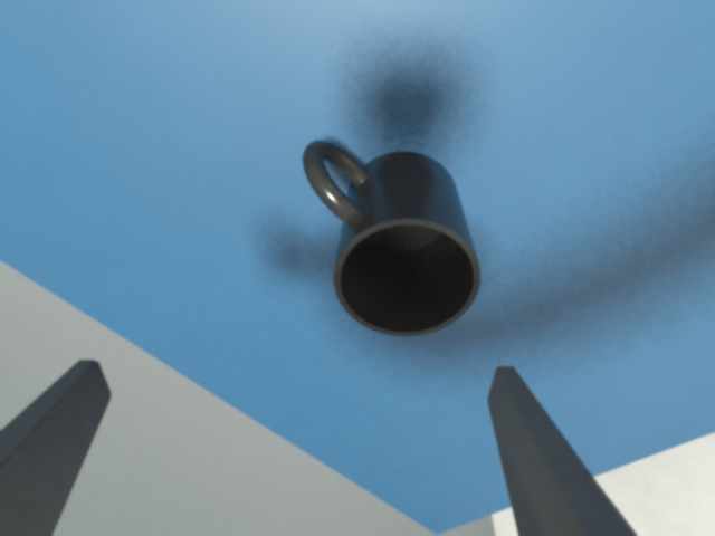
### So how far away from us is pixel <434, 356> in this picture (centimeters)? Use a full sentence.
The camera depth at pixel <434, 356> is 34.9 centimeters.

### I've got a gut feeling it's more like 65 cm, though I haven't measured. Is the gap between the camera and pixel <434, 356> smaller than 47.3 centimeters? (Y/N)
Y

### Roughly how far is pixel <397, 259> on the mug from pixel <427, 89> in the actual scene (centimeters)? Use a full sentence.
The straight-line distance between pixel <397, 259> on the mug and pixel <427, 89> is 10 centimeters.

